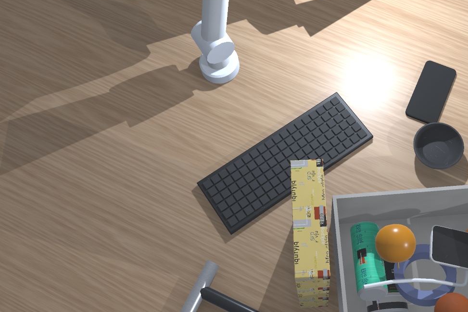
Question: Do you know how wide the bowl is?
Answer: Roughly 10.2 centimetres

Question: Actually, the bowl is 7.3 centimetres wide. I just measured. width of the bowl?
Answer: 7.3 centimetres

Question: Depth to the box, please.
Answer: Roughly 66.5 centimetres

